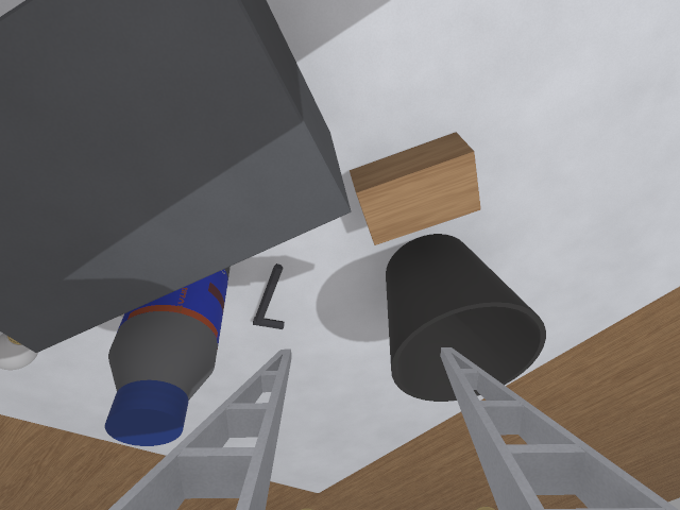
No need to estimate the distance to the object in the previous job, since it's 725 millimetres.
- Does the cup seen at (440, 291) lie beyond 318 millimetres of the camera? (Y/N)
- N
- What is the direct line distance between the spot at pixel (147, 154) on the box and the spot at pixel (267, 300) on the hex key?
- Around 159 millimetres.
